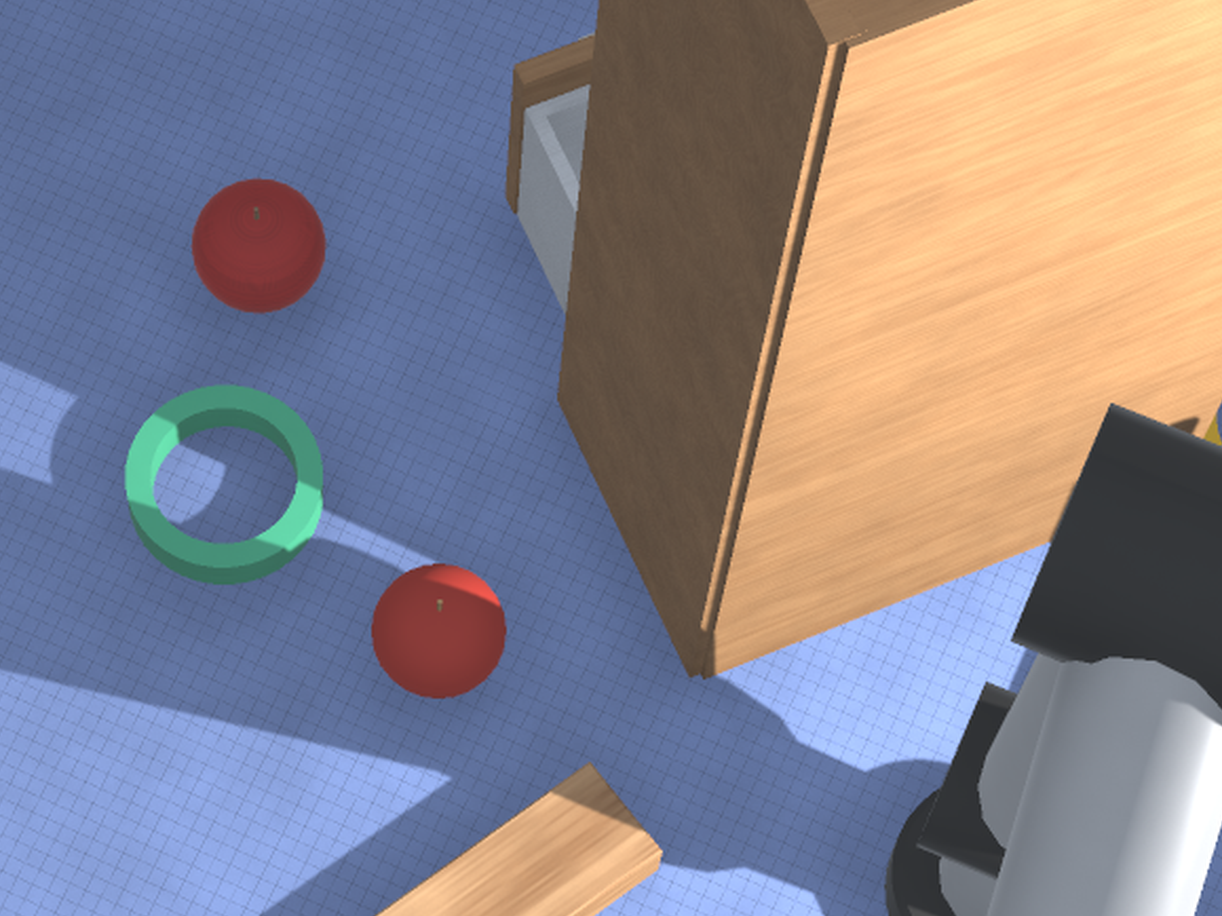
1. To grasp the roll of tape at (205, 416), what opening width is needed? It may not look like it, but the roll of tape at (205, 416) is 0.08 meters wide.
0.08 meters
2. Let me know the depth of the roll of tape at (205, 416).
Depth: 1.6 meters.
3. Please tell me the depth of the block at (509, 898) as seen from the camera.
1.52 meters from the camera.
